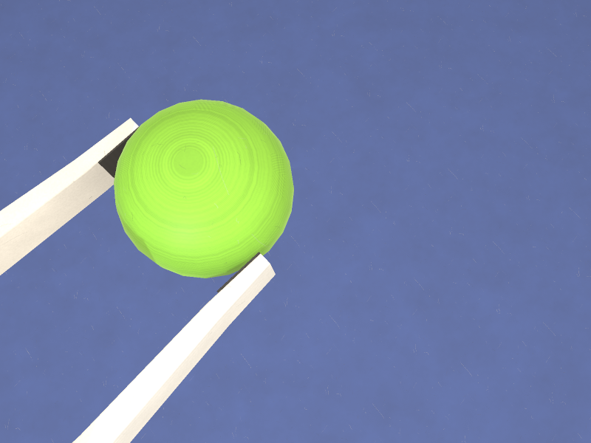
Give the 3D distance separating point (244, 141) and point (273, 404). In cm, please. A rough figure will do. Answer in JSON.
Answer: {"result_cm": 88}
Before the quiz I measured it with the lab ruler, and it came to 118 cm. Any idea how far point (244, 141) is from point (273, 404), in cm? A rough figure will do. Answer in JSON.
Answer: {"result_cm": 118}
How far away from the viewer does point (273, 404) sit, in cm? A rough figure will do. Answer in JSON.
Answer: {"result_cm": 139}
